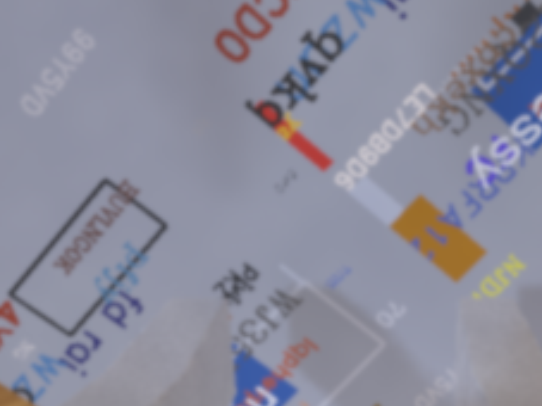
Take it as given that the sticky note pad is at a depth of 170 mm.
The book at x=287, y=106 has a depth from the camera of 125 mm.
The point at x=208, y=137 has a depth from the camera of 129 mm.
